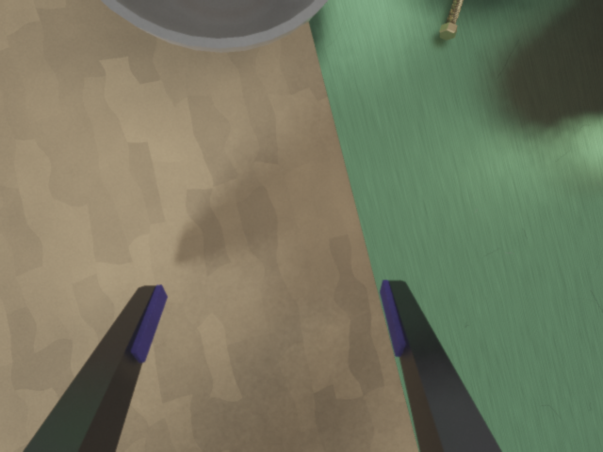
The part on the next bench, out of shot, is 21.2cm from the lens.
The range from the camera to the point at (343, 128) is 13.5cm.
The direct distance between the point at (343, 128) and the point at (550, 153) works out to 9.5cm.
